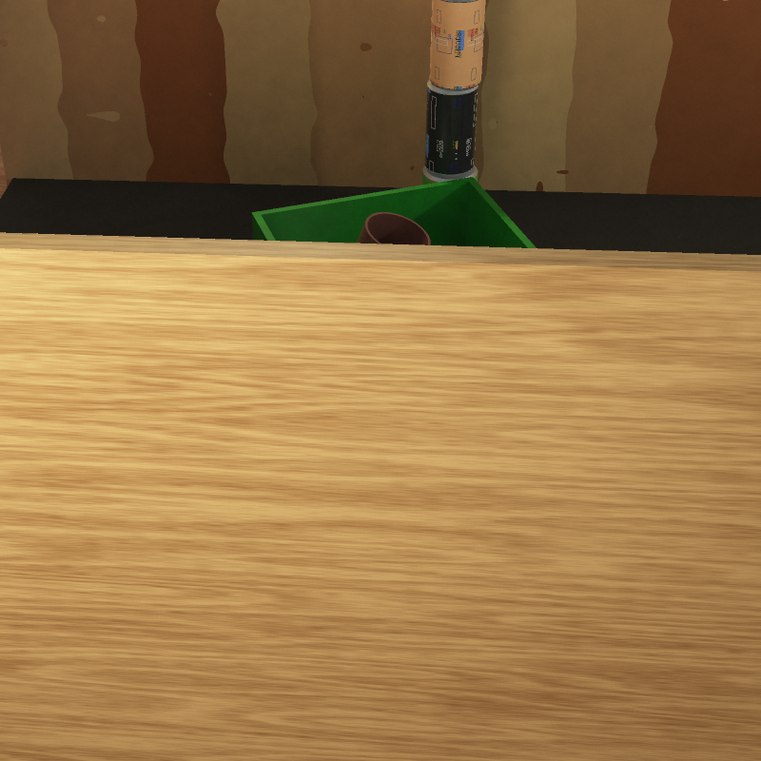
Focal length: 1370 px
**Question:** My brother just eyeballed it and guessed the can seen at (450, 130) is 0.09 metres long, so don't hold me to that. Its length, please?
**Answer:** about 0.11 metres

